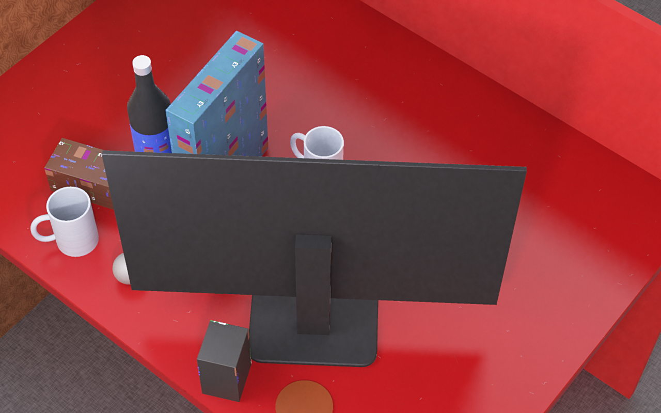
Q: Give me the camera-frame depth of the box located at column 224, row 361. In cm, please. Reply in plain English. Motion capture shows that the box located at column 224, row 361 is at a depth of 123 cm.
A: The camera is 123 cm from the box located at column 224, row 361.
